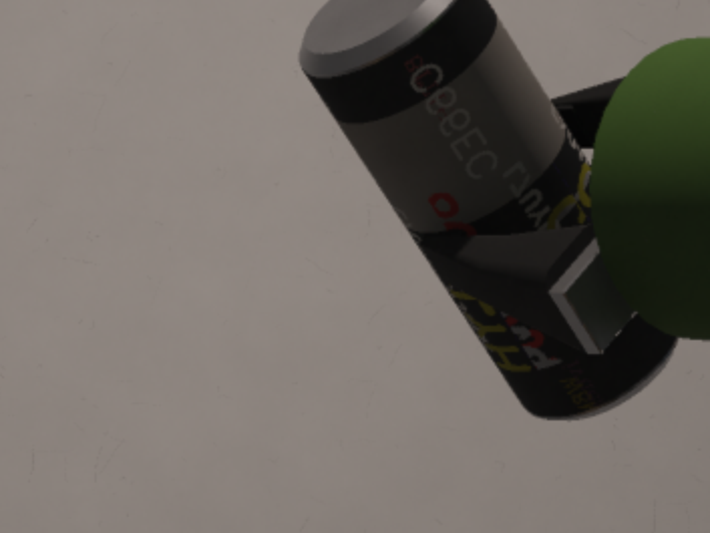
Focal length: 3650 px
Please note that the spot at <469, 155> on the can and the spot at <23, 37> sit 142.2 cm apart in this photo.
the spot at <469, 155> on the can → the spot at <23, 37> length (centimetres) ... 142.2
